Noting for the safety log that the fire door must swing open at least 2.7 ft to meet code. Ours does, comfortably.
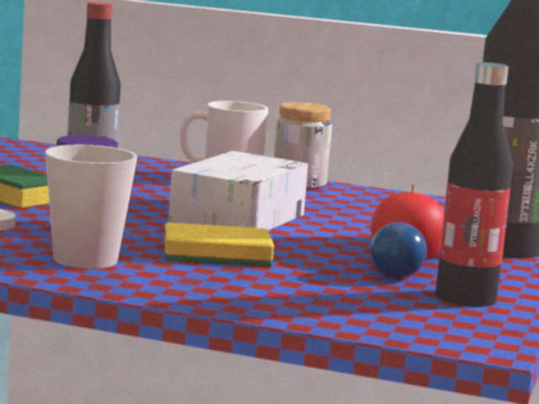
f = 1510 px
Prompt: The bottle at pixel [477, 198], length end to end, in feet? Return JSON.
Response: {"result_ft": 0.8}

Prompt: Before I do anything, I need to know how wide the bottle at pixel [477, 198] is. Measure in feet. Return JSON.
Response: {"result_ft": 0.2}

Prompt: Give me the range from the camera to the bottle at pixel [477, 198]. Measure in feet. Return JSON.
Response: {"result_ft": 4.7}

